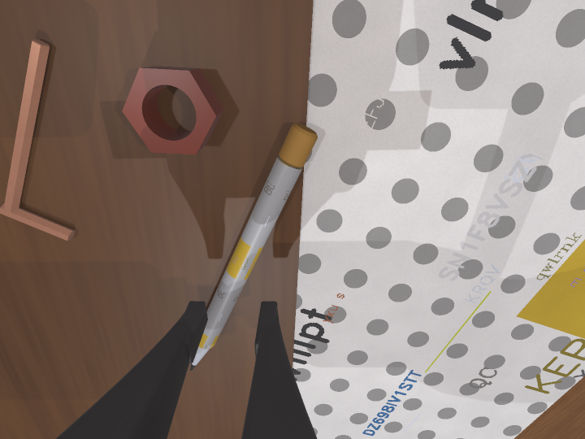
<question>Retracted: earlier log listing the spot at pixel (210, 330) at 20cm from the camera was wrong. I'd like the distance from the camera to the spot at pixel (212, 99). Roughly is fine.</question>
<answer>About 11cm.</answer>
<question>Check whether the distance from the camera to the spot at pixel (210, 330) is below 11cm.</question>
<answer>No.</answer>
